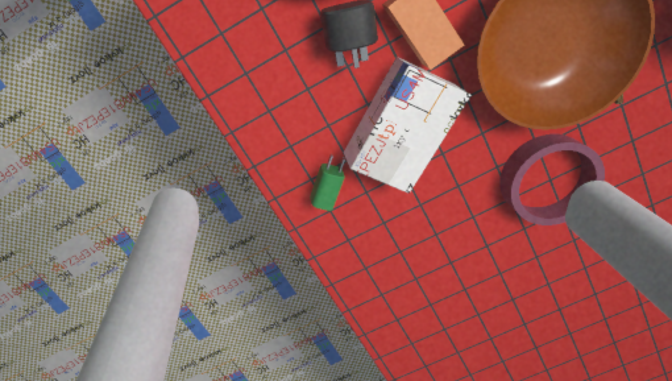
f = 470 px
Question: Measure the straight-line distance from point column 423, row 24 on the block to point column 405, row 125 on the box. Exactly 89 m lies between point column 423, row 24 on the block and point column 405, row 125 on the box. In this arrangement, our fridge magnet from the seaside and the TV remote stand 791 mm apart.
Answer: It looks closer to 89 mm, so I'd double-check that 89 m.

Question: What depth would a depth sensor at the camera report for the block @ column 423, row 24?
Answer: 408 mm

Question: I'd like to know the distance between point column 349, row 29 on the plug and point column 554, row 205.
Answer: 306 mm

